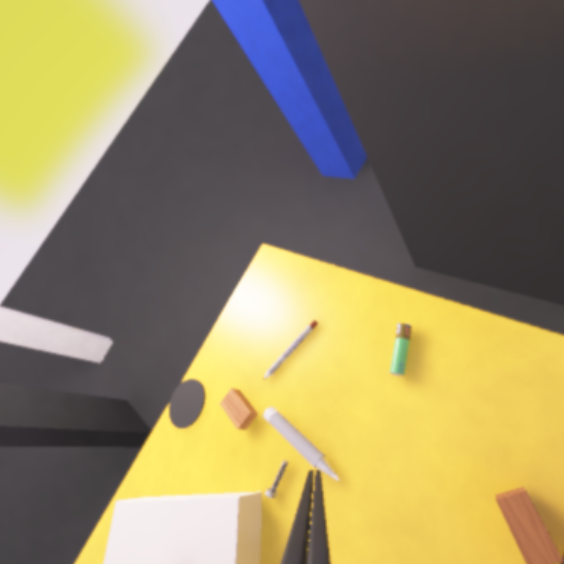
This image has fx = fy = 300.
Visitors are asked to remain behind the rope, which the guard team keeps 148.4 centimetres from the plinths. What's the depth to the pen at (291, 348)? 45.3 centimetres
